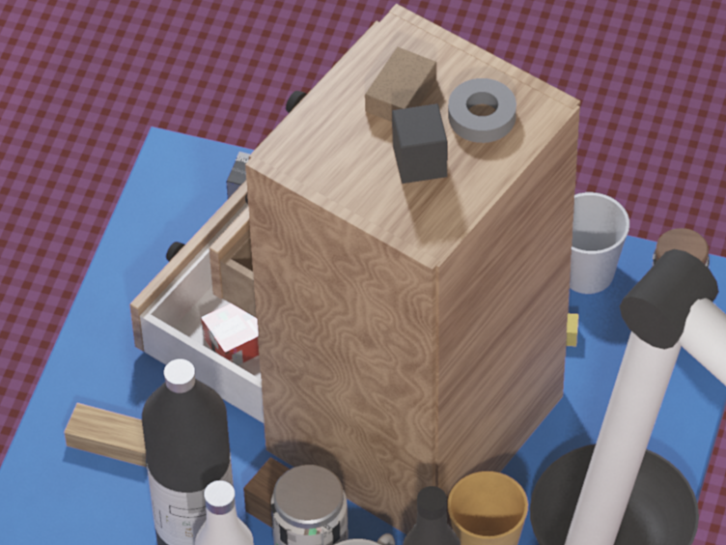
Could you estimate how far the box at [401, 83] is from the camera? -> About 3.2 m.
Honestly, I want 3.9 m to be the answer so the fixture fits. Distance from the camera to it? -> About 3.2 m.
